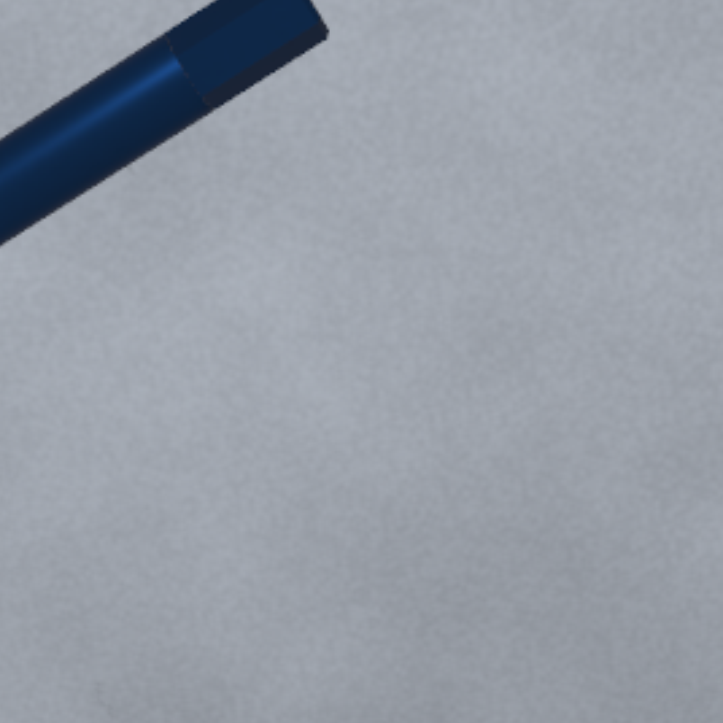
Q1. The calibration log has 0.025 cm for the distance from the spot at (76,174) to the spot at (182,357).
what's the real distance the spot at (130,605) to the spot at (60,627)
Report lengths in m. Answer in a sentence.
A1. I get 0.007 meters.

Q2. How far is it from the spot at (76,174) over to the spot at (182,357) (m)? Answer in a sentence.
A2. 0.025 cm can't be right. It looks like about 0.025 meters.

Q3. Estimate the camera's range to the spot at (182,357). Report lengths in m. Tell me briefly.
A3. Roughly 0.123 meters from the viewpoint.

